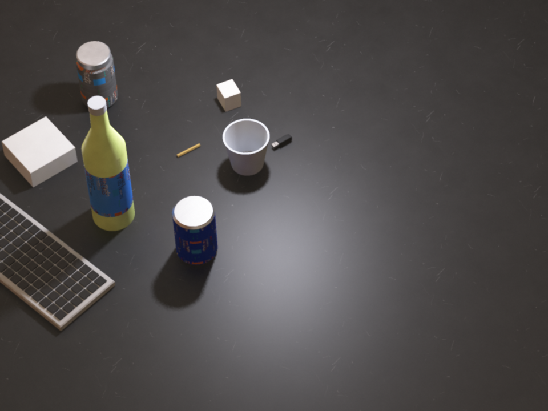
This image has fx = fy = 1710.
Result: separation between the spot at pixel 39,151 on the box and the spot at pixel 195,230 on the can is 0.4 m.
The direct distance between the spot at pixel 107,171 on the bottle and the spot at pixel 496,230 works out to 0.7 m.
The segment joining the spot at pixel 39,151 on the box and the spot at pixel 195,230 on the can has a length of 0.4 m.
